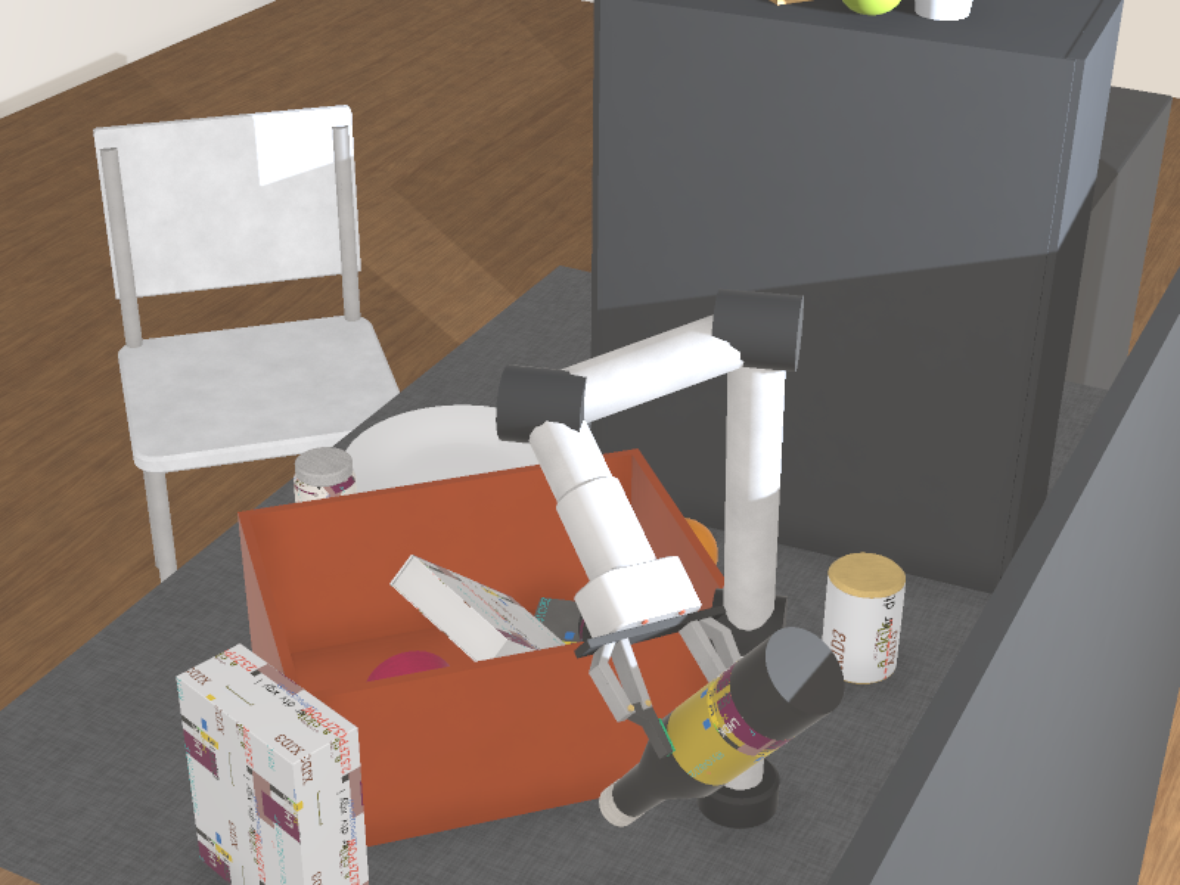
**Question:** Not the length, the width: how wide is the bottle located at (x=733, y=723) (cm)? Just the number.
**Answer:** 6

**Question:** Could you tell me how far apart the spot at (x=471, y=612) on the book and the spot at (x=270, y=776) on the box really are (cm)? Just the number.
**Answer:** 26

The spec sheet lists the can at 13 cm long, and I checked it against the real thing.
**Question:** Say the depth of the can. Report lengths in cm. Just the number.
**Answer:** 180

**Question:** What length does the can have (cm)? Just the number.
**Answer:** 13

